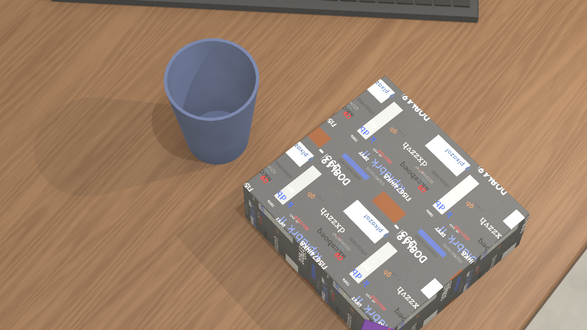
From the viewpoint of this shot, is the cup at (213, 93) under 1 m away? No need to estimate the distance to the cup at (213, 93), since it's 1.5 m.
No.
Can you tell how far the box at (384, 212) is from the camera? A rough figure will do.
1.4 m.
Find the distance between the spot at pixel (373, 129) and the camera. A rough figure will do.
1.4 m.
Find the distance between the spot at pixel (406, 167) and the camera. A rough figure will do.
1.4 m.
